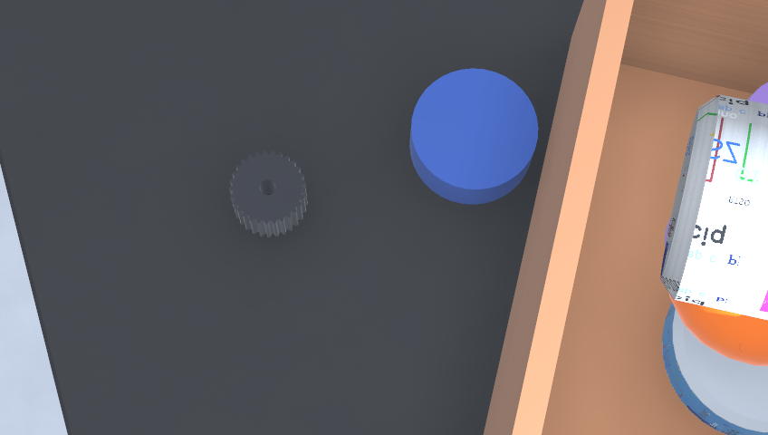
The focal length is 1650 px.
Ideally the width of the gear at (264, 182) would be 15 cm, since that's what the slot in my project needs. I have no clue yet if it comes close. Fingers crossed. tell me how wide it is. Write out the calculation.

Depth ≈ 75.2 cm
Edges: (231, 197), (306, 189)
Size in pixels = √((306 - 231)² + (197 - 189)²) = 75 px
Real size = depth · size in pixels / focal length = 75.2 · 75 / 1650 = 3.4 cm
